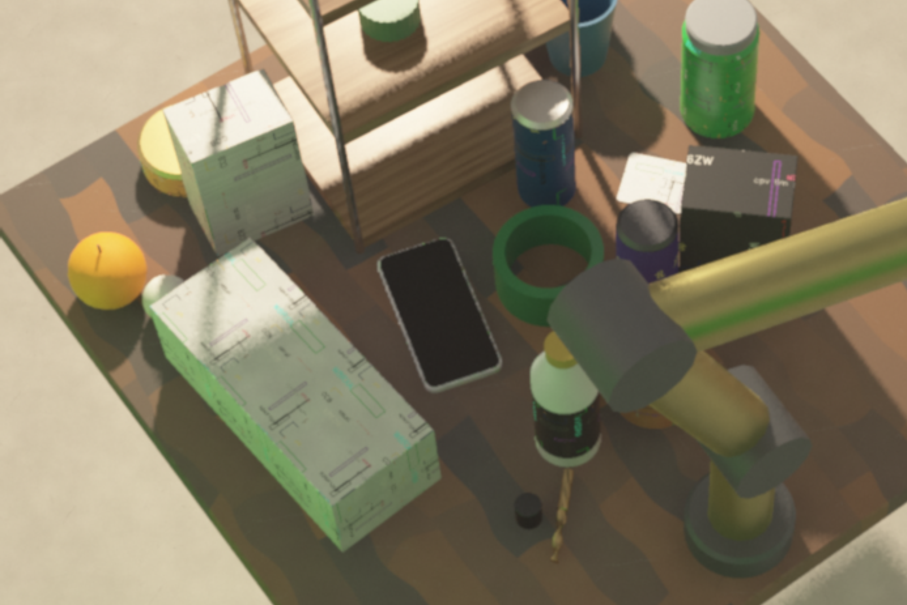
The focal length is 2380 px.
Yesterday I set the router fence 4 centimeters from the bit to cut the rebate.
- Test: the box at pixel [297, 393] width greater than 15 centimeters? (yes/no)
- No
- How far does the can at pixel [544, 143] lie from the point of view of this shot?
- 206 centimeters
